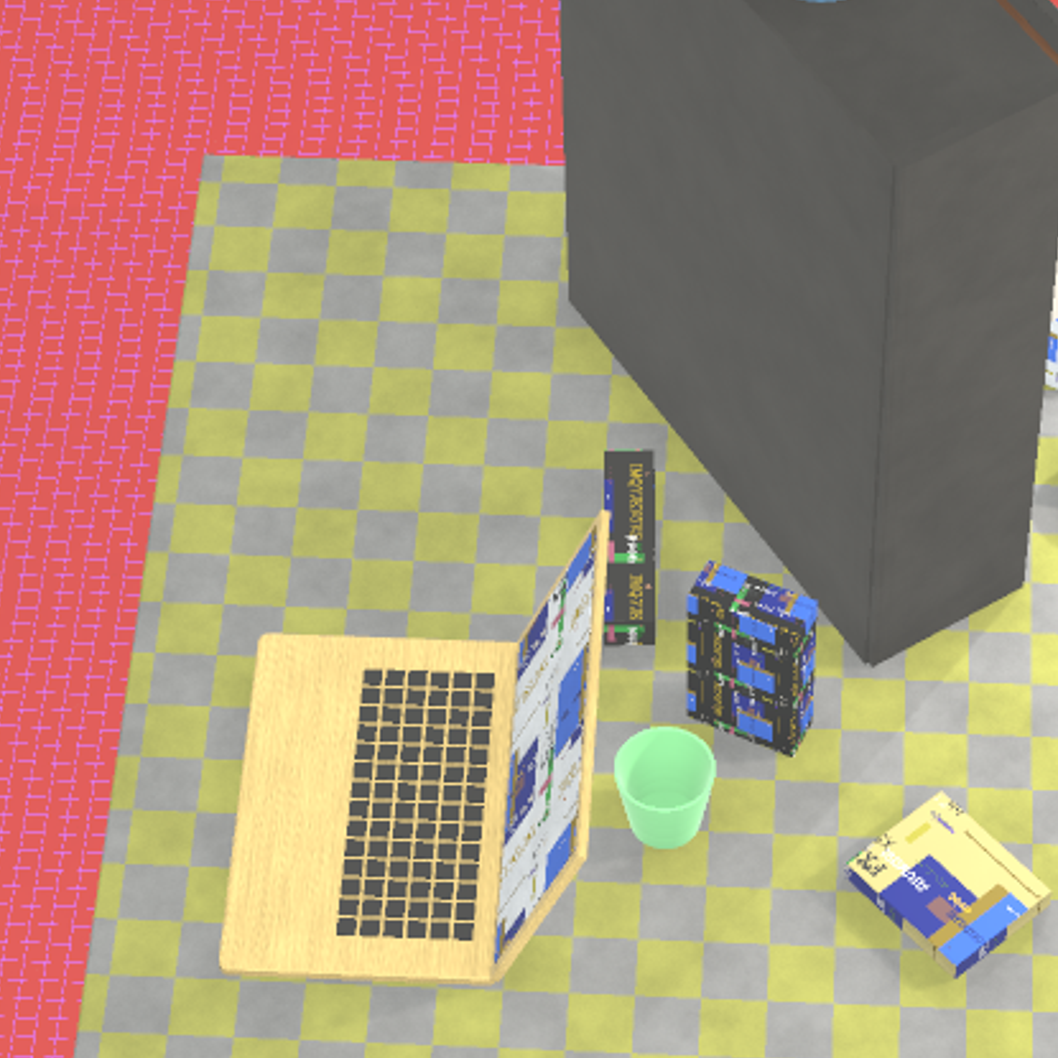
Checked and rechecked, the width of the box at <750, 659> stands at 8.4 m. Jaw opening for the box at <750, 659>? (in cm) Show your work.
8.4 m can't be right, so I'll go by the picture.
Distance: about 364.3 cm
Edges: (689, 656), (814, 661)
Span in the image = sqrt((814 - 689)^2 + (661 - 656)^2) = 125 px
Focal length: about 4450 px
True span = distance * span in the image / focal length = 364.3 * 125 / 4450 = 10.2 cm
